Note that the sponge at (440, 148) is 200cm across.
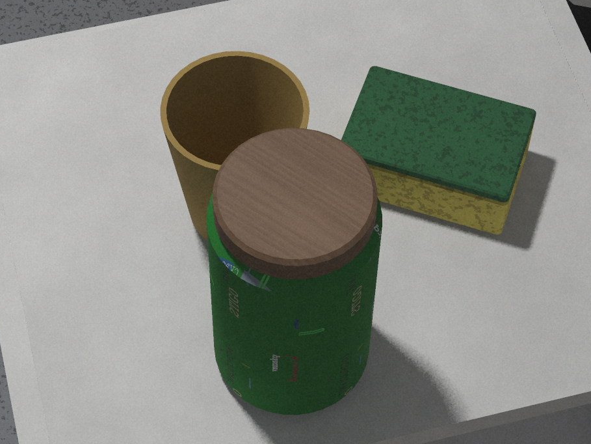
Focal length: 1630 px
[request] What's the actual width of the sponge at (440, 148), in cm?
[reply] That 200cm doesn't fit this picture. I'd estimate 9cm.
